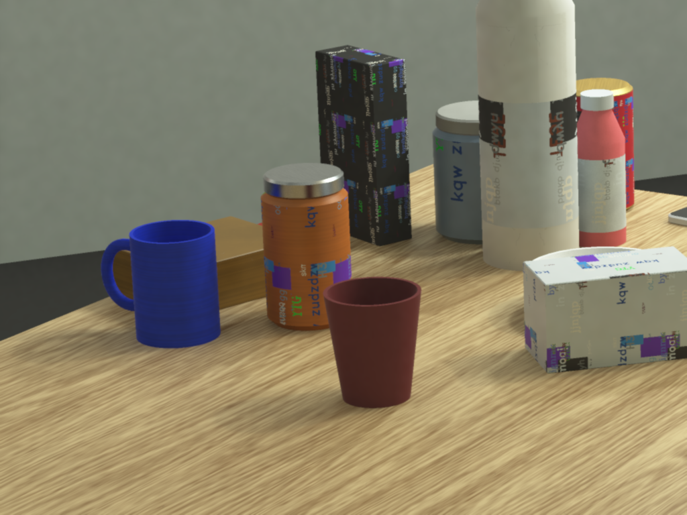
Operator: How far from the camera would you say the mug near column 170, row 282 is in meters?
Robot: around 2.24 metres
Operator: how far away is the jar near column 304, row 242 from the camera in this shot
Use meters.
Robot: around 2.26 metres
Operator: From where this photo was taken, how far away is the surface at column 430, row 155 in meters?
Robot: around 5.87 metres
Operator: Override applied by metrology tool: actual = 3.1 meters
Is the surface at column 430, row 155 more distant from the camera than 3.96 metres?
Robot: no
